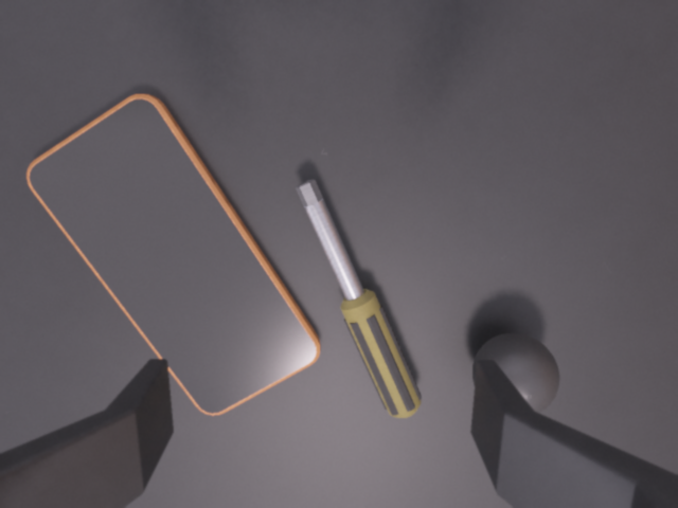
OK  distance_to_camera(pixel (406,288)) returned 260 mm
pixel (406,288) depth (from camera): 260 mm
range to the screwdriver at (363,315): 244 mm
